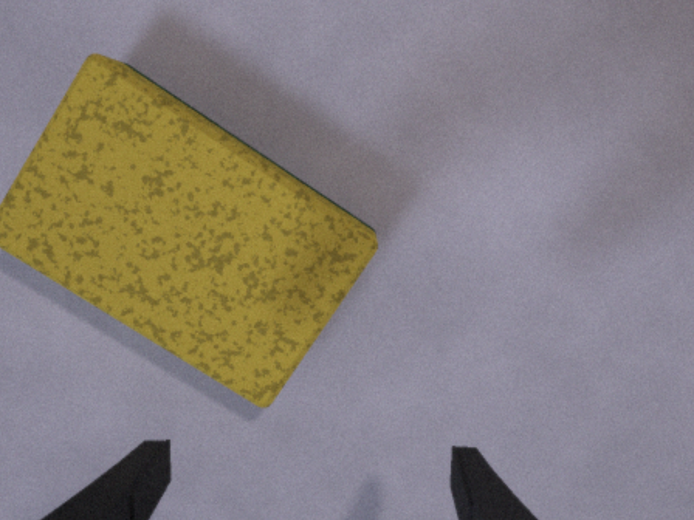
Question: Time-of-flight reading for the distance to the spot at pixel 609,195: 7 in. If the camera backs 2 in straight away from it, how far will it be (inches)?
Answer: 9 in

